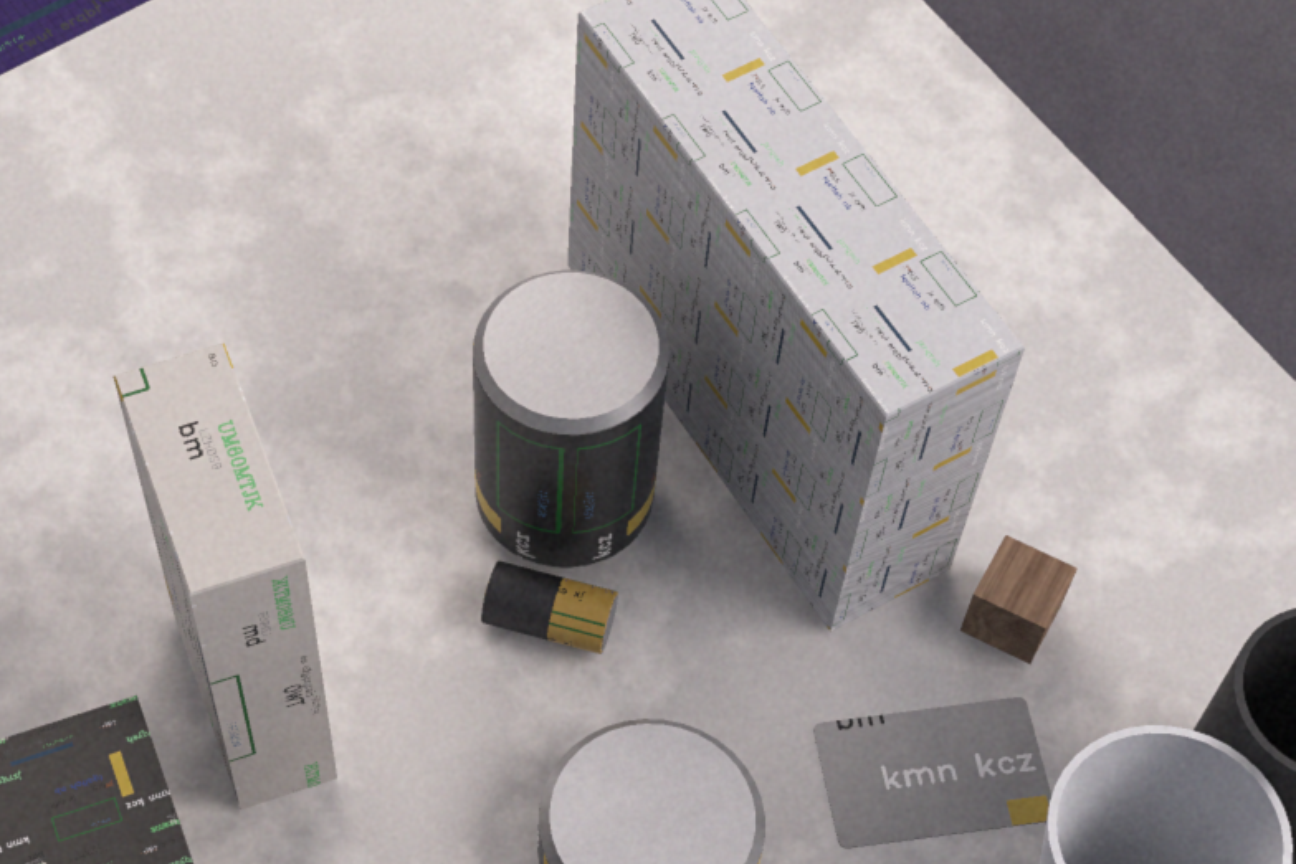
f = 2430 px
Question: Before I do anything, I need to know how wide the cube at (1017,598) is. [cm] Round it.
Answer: About 3 centimetres.

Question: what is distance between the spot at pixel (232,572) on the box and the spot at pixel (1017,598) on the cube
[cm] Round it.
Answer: About 33 centimetres.

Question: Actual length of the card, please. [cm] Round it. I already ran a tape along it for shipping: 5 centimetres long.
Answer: 5 centimetres.

